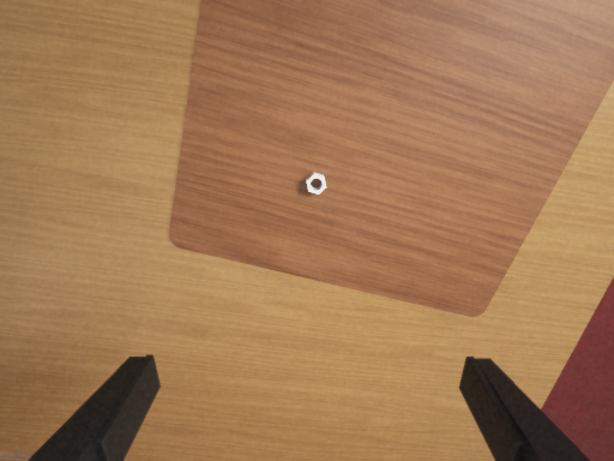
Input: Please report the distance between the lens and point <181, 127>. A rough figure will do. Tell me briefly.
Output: The distance from the camera to point <181, 127> is 28 cm.
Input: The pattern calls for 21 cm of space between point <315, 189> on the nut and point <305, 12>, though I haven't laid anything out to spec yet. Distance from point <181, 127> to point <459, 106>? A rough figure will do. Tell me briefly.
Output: The Euclidean distance from point <459, 106> to point <181, 127> measures 23 cm.
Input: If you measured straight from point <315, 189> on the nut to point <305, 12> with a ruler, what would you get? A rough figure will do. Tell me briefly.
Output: Measured in 3D, the distance from point <315, 189> on the nut to point <305, 12> is 13 cm.
